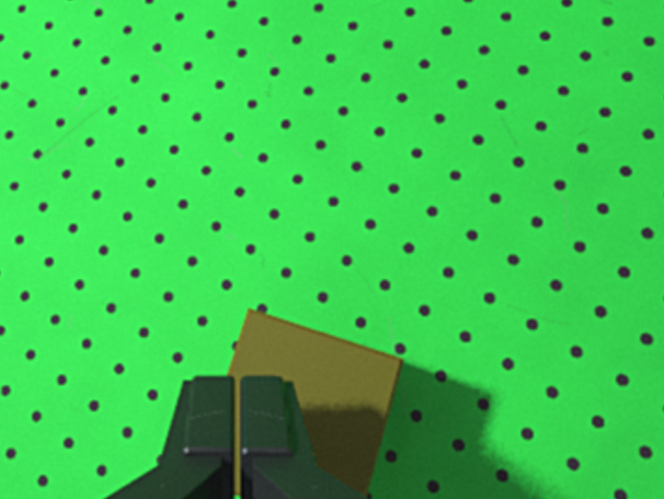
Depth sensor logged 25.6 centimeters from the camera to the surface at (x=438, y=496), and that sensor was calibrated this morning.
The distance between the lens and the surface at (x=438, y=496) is 25.6 centimeters.
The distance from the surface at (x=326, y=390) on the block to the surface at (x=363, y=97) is 12 centimeters.
